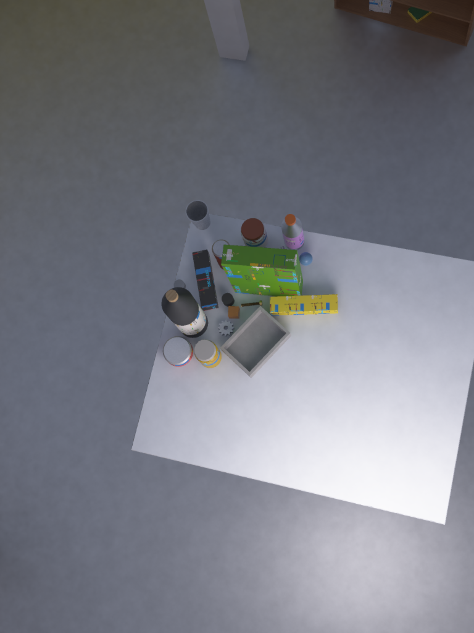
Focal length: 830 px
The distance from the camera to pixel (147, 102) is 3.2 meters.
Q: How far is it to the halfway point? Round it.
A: That would be 1.6 meters.
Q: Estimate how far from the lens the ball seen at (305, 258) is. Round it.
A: The scene depth at the ball seen at (305, 258) is 2.1 meters.
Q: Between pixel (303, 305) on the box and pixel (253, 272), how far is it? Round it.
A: Measured point to point, pixel (303, 305) on the box and pixel (253, 272) are 0.2 meters apart.
